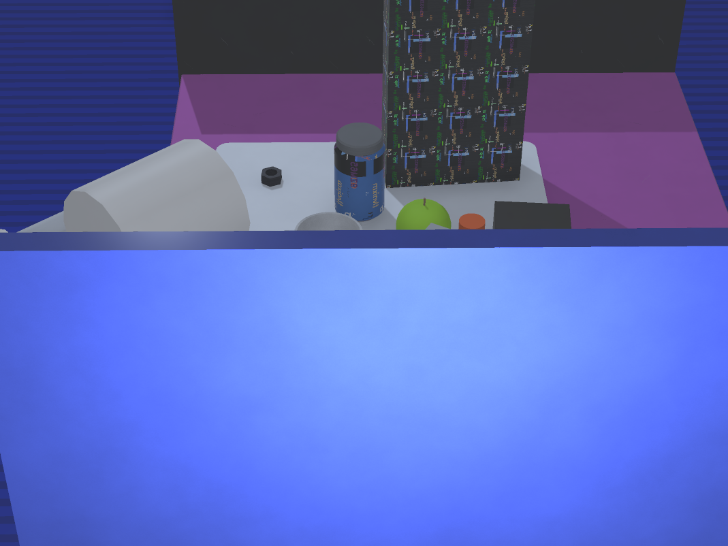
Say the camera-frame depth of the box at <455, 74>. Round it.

182 cm

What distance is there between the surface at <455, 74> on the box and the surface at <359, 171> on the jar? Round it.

18 cm

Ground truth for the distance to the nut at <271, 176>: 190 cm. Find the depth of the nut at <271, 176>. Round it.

190 cm

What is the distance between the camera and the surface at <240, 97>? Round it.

209 cm

